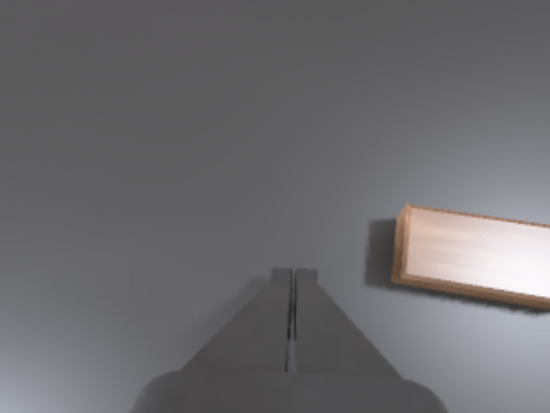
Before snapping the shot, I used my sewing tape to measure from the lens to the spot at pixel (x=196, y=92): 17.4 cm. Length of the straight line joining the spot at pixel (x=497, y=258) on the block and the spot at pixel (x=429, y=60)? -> 8.3 cm
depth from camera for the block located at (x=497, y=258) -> 12.6 cm
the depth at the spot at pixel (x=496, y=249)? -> 12.6 cm
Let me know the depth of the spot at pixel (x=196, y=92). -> 17.4 cm
